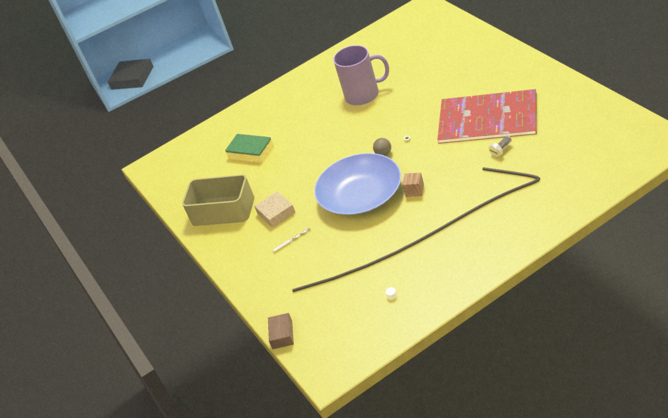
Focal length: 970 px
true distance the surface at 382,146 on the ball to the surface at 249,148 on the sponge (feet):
1
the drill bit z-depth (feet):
6.4
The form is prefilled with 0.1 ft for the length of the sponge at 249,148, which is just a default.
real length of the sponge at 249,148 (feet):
0.3
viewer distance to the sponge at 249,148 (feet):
7.1
